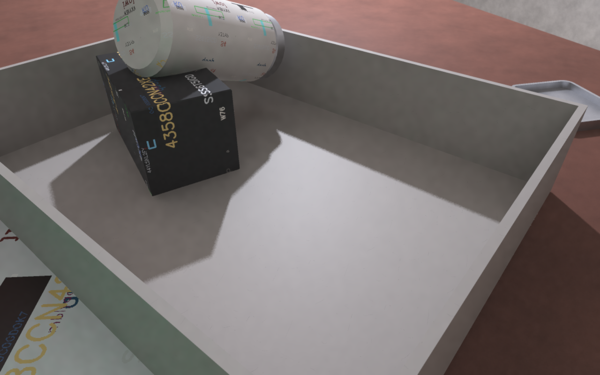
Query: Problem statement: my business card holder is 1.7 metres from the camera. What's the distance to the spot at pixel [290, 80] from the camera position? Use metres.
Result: 0.471
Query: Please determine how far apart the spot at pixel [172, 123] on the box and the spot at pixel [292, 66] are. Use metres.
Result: 0.189
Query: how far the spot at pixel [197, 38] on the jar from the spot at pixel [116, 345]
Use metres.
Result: 0.226
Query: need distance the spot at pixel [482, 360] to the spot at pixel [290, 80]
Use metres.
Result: 0.338
